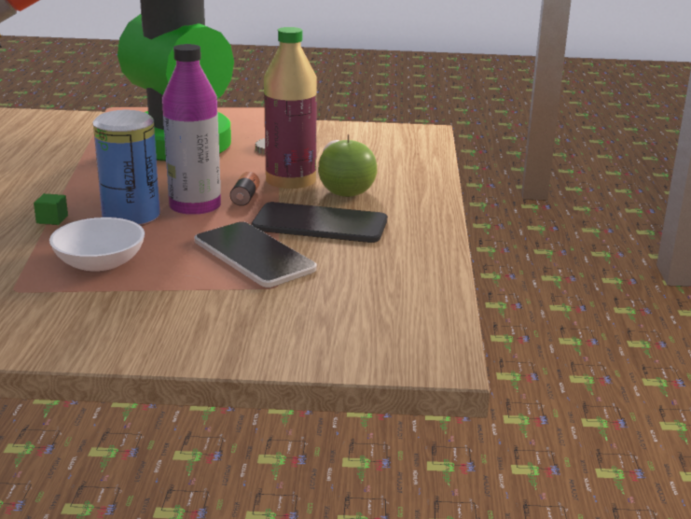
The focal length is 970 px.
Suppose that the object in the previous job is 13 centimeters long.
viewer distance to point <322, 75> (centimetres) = 515
